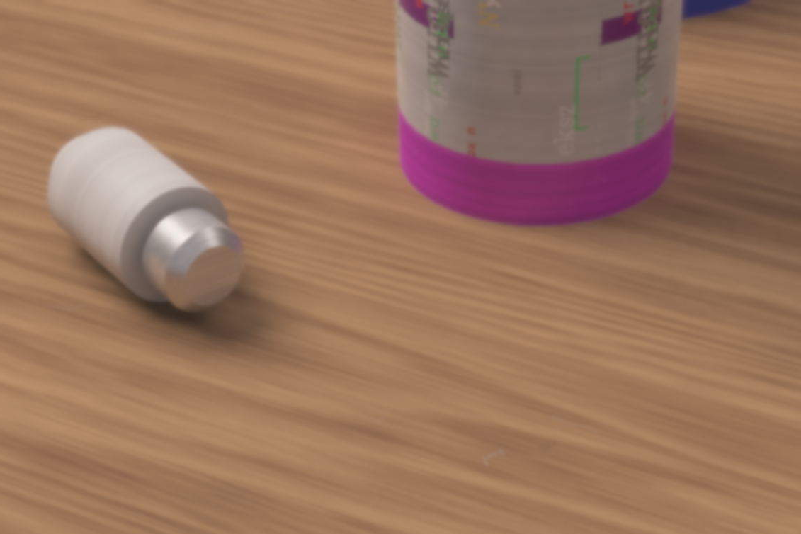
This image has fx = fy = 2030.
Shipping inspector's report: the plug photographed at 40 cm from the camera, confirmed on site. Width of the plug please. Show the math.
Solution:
Depth = 40.0 cm (given)
Opposite edges: (106, 268), (186, 172)
Apparent size = √((186 - 106)² + (268 - 172)²) = 125 px
Physical size = depth × apparent size / focal length = 40.0 × 125 / 2030 = 2.5 cm
